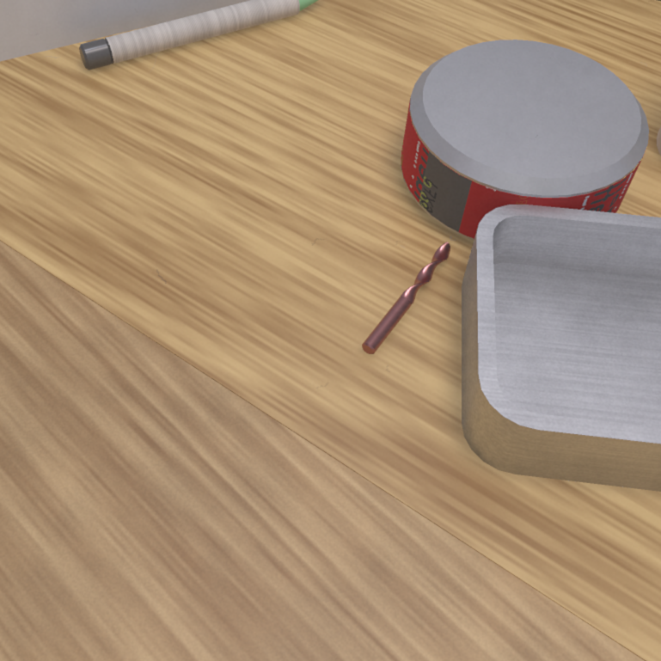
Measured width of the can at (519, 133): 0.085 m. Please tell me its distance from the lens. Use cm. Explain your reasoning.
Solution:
Real size = 8.5 cm (given)
Edges: (401, 156), (642, 109)
Size in the image = √((642 - 401)² + (156 - 109)²) = 246 px
Focal length ≈ 830 px
Distance = focal length · real size / size in the image = 830 · 8.5 / 246 = 28.7 cm
